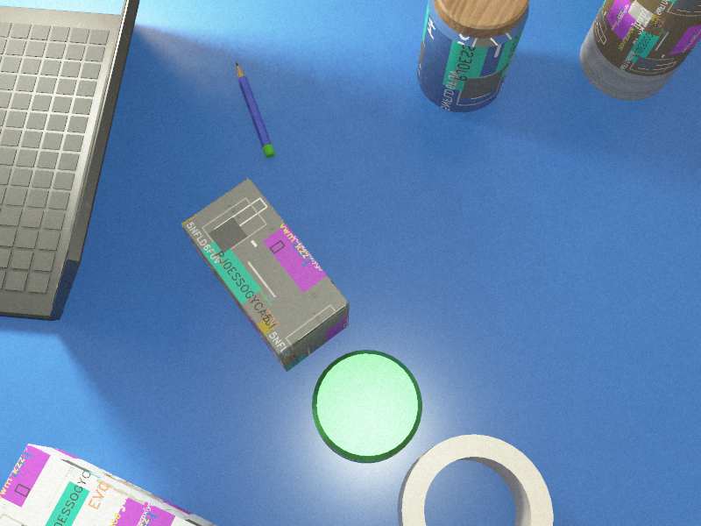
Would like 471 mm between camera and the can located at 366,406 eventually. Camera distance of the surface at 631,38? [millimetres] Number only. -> 581
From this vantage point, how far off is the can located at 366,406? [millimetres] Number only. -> 526
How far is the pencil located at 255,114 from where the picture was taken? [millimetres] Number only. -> 637
